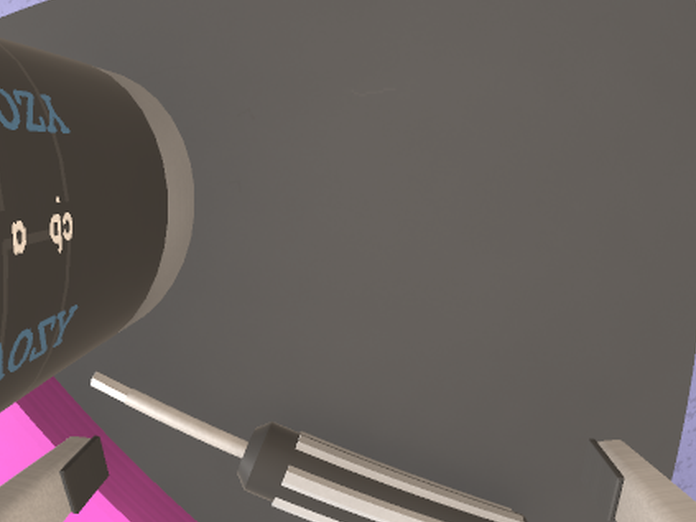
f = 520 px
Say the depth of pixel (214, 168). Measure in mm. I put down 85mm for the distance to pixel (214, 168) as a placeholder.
111mm
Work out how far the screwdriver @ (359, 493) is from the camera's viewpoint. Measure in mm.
103mm
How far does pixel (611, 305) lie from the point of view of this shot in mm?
109mm
